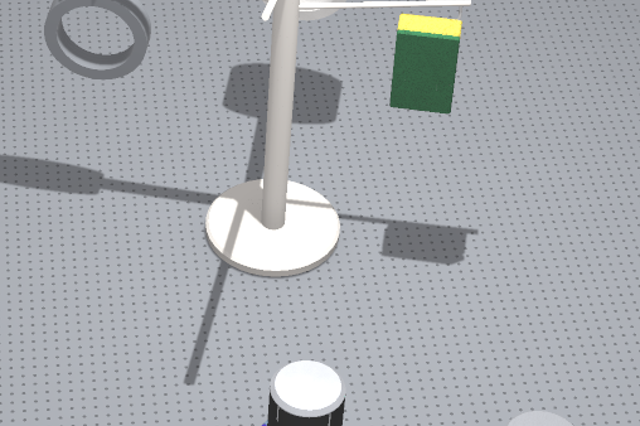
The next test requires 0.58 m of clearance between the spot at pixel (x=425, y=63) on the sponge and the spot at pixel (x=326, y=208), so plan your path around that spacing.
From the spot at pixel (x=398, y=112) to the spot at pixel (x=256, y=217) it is 0.25 m.
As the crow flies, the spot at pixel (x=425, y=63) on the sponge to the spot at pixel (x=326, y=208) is 0.27 m.
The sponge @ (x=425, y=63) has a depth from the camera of 1.86 m.
